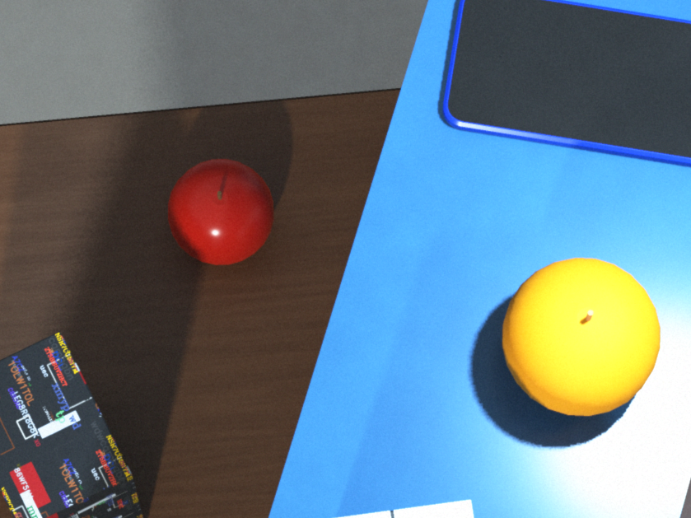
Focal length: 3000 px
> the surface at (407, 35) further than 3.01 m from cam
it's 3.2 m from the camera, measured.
yes
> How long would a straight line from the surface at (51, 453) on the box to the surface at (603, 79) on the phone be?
I get 0.46 m.
